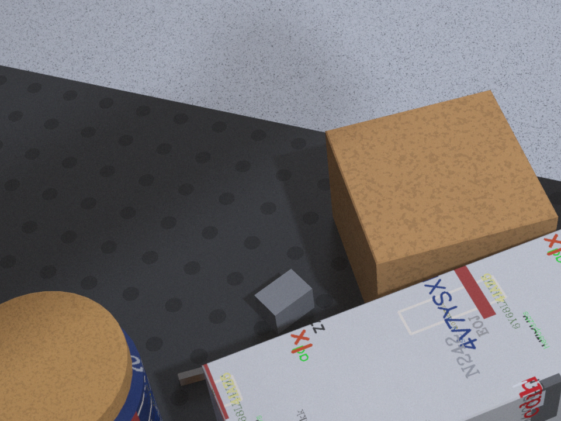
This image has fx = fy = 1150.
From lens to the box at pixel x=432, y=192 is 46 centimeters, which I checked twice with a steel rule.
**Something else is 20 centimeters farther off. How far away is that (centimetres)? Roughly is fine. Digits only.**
66

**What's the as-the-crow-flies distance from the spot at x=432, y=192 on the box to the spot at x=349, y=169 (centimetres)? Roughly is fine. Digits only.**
4

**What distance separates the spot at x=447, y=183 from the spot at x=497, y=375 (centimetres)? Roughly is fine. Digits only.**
9

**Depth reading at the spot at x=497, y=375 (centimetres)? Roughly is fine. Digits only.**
40

